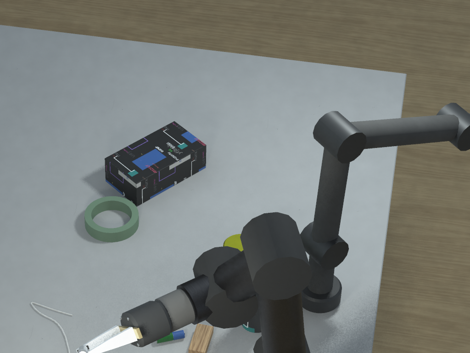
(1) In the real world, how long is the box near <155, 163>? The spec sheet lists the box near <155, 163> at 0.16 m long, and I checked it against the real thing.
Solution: 0.16 m
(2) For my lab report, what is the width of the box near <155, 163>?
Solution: 0.09 m
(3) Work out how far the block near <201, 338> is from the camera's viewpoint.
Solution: 2.18 m
